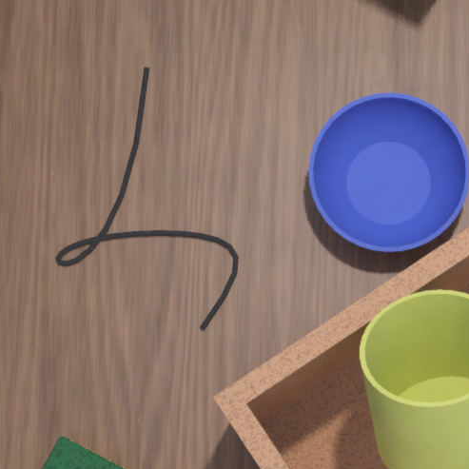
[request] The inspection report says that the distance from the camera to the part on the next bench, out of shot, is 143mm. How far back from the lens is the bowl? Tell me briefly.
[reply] Somewhere near 1321mm.
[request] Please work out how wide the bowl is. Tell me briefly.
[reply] Around 105mm across.
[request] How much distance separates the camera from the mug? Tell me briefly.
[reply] Its depth is about 1191mm.
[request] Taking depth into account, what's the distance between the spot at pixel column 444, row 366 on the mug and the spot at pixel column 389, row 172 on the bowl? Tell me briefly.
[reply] I'd say 183mm.
